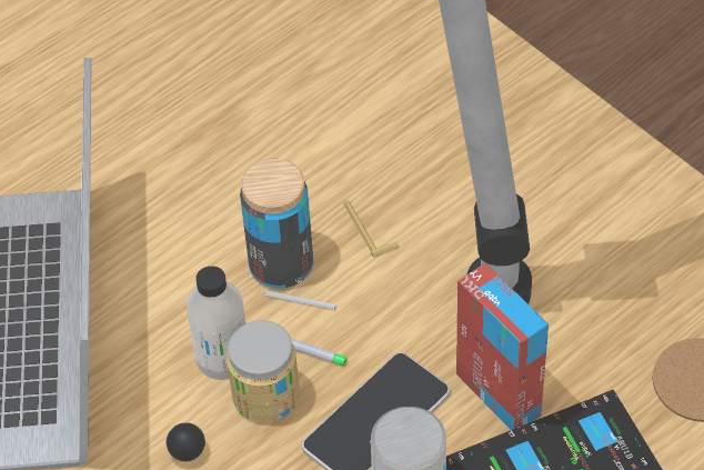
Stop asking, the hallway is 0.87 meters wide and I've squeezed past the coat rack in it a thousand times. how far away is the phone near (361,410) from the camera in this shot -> About 2.02 meters
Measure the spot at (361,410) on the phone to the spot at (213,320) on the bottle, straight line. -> About 0.18 meters
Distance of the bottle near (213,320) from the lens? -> About 1.98 meters
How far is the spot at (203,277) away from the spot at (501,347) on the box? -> About 0.31 meters
